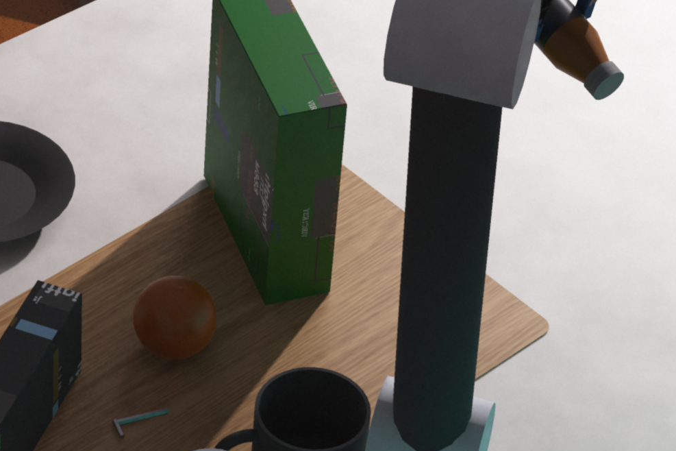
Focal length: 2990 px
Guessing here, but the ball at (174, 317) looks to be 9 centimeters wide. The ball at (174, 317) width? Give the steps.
Depth ~ 235.6 cm
Opposite edges: (133, 317), (216, 317)
Apparent size = 216 - 133 = 83 px
Physical size = depth * apparent size / focal length = 235.6 * 83 / 2990 = 6.5 cm
